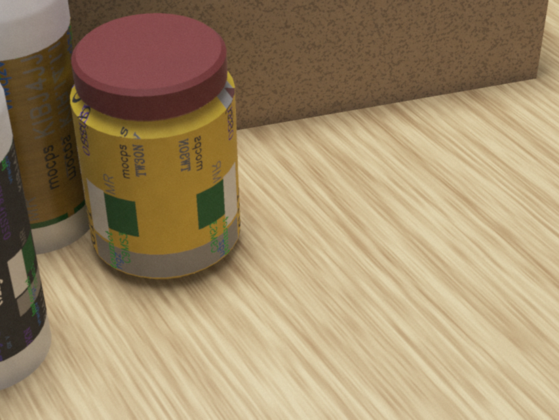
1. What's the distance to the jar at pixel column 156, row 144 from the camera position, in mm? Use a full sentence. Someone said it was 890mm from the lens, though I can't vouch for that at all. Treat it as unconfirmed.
The range from the camera to the jar at pixel column 156, row 144 is 444mm.
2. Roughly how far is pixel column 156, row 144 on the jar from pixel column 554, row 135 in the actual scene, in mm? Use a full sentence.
The 3D distance between pixel column 156, row 144 on the jar and pixel column 554, row 135 comes to 231mm.
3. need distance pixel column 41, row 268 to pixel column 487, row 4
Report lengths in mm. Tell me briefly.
Straight-line distance, pixel column 41, row 268 to pixel column 487, row 4: 261mm.
